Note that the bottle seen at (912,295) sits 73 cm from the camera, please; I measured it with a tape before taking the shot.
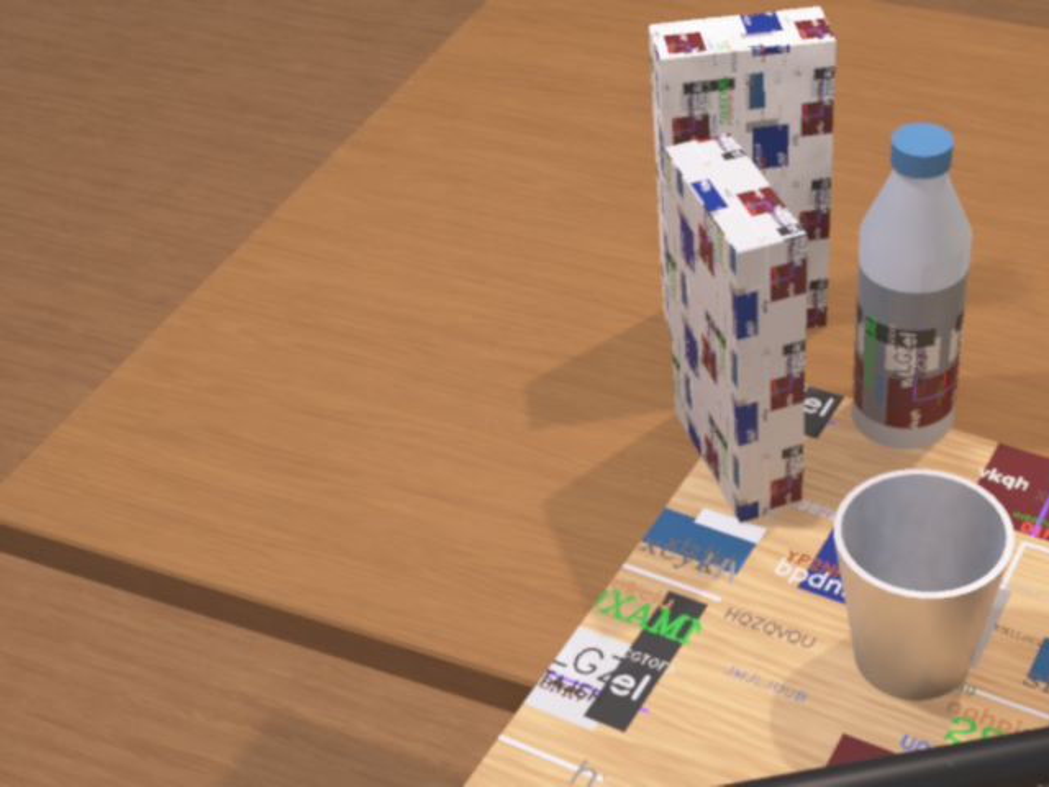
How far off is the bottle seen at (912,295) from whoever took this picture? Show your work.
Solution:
Distance = 73.0 cm (your figure)
No estimate is needed, so the answer is 73.0 cm.
